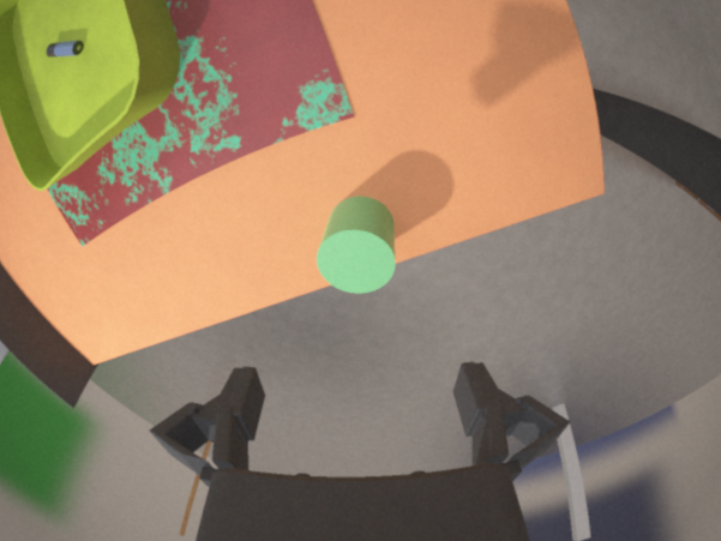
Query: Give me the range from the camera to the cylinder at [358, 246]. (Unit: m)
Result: 0.186 m
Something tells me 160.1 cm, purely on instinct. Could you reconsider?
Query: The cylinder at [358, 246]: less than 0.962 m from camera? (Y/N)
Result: Y
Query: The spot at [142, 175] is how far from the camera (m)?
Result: 0.21 m
